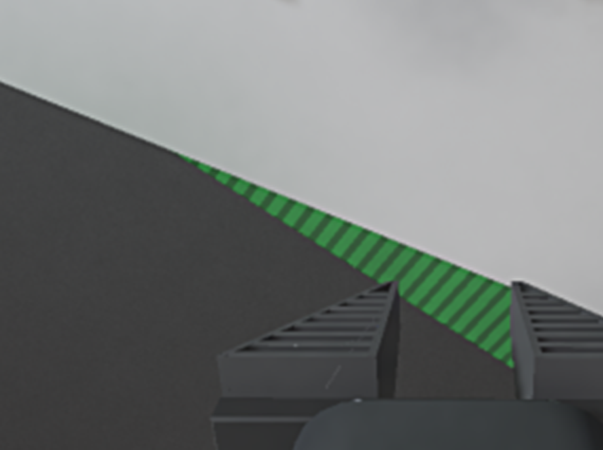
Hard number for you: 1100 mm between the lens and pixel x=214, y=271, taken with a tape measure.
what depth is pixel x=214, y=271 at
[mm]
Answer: 1100
